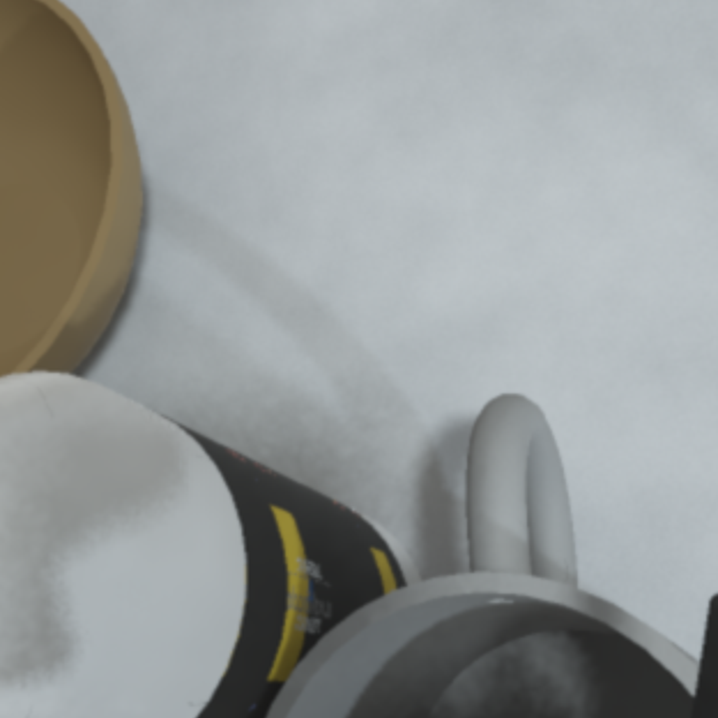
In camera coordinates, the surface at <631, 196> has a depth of 27.8 centimeters.
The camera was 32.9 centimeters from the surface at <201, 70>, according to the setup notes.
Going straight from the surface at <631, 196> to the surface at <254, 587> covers 14.9 centimeters.
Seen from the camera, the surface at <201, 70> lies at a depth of 32.9 centimeters.
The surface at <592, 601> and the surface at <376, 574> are 6.9 centimeters apart.
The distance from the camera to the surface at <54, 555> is 14.1 centimeters.
